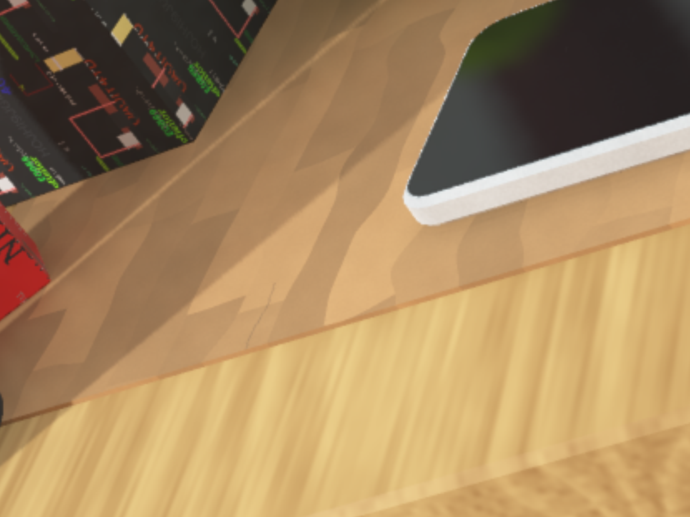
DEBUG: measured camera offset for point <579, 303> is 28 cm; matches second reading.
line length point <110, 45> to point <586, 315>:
14.8 cm.
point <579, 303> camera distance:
28 cm.
